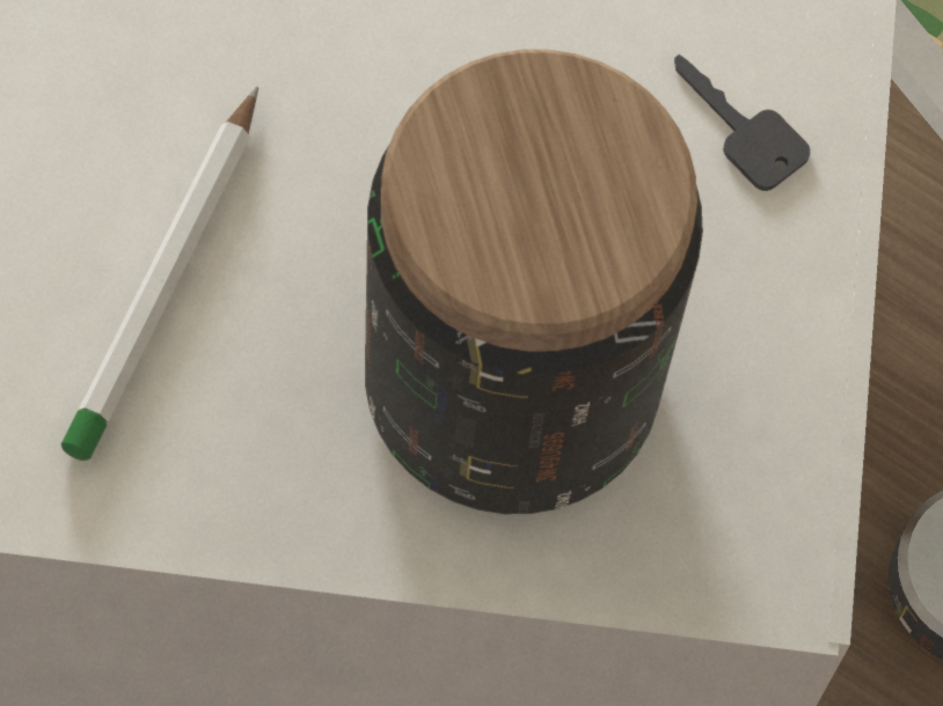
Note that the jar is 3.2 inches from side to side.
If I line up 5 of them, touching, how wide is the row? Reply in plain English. Going by the figure you gave, it's 16 inches.
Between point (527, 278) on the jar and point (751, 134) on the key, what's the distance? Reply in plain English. I get 7 inches.
